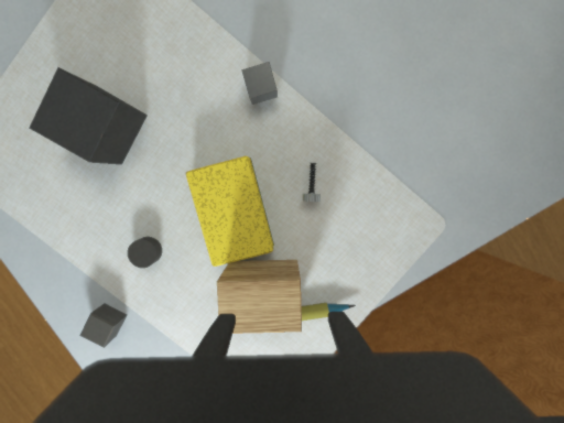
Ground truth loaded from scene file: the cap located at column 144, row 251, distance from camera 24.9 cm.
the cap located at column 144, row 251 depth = 24.9 cm
